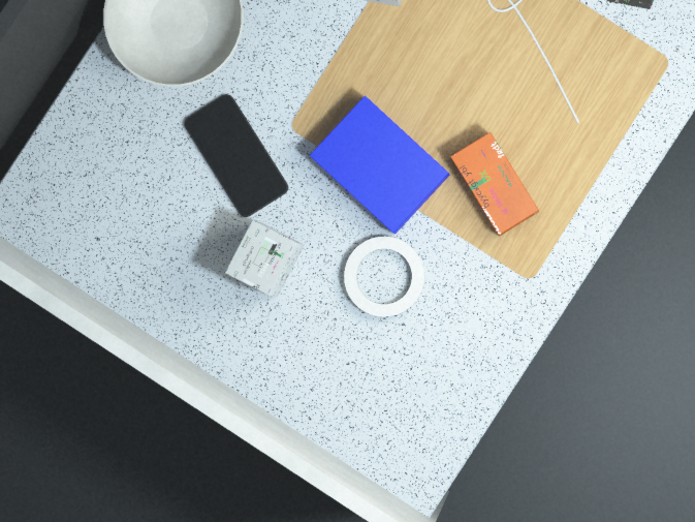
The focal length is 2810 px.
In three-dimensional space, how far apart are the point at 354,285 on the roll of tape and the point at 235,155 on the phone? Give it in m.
0.24
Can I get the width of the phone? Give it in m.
0.07
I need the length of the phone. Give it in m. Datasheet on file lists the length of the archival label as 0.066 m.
0.16
